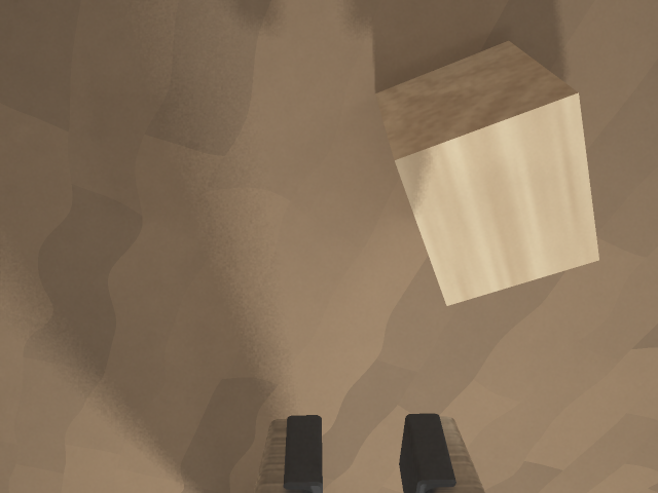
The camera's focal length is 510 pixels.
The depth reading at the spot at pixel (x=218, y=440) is 11 inches.
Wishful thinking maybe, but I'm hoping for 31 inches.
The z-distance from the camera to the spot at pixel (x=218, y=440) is 11 inches.
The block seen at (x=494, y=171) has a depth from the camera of 5 inches.
